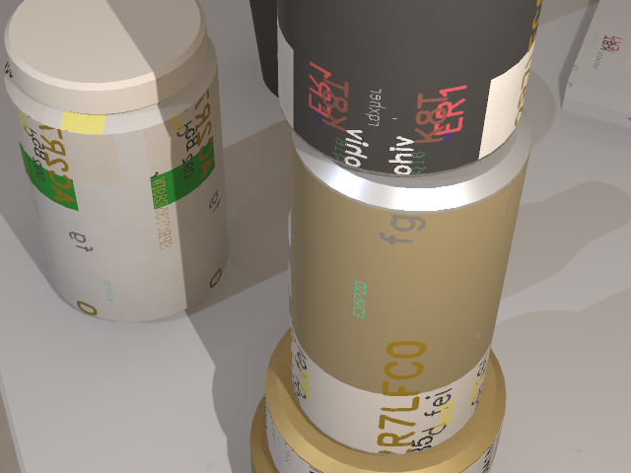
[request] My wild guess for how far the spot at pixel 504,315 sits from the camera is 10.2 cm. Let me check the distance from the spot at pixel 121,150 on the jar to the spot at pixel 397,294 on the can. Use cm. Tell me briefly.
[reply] Around 15.4 cm.
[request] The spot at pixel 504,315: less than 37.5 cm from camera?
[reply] No.
